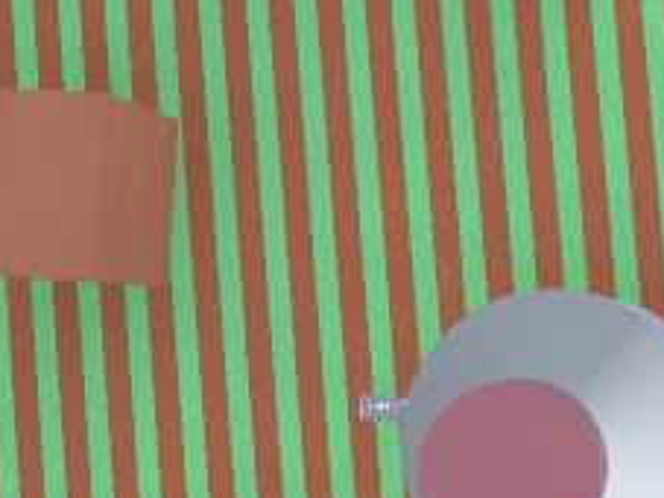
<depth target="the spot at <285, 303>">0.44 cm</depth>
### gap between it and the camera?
Roughly 0.441 m. The 0.44 cm figure must have the wrong number or unit.

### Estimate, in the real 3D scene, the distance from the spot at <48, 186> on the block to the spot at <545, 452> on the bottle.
Roughly 0.219 m.

